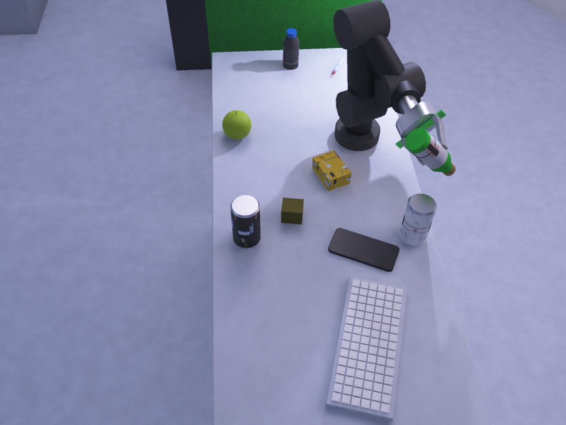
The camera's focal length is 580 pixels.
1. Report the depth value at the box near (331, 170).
1476 millimeters.
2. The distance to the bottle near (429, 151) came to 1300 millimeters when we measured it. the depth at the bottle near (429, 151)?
1300 millimeters.
